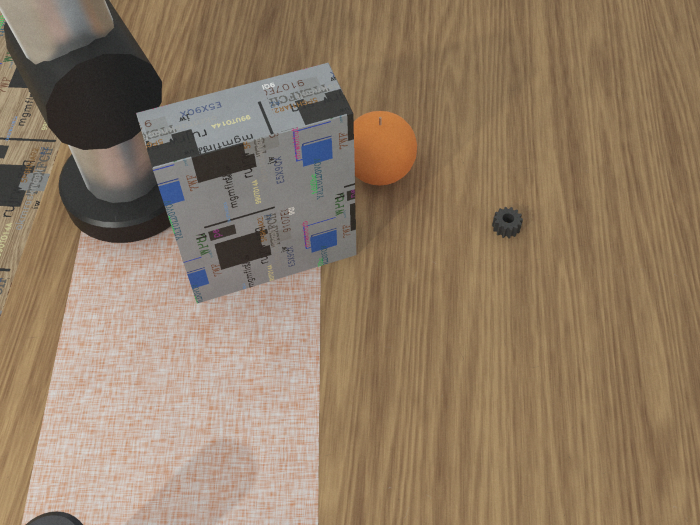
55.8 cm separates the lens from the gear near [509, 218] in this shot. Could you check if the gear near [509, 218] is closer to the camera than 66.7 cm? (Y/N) Y
